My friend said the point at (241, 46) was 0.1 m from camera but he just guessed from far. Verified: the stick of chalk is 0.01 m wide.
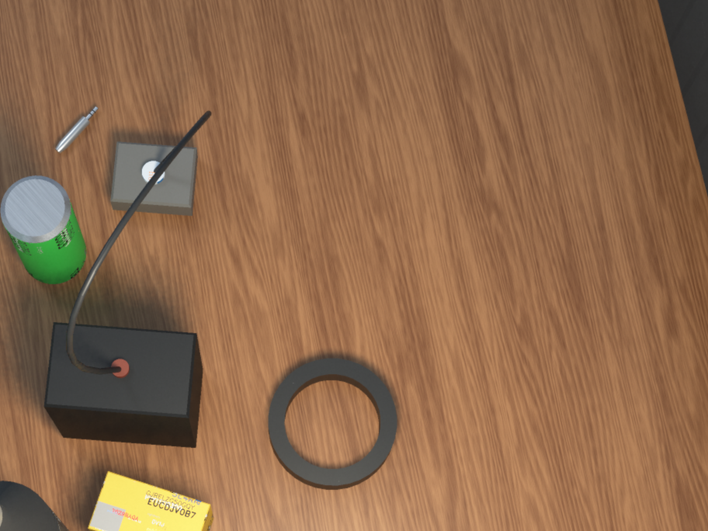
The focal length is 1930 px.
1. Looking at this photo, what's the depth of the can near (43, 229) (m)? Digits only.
1.44
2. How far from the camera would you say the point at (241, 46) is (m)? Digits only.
1.62
